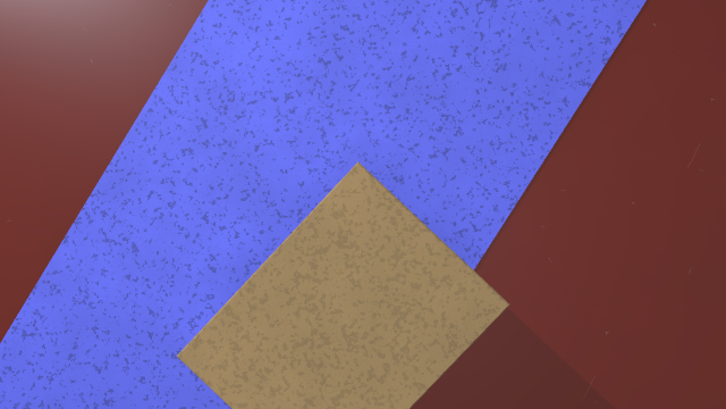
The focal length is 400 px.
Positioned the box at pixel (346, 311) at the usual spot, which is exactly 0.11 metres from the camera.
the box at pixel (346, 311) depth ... 0.11 metres
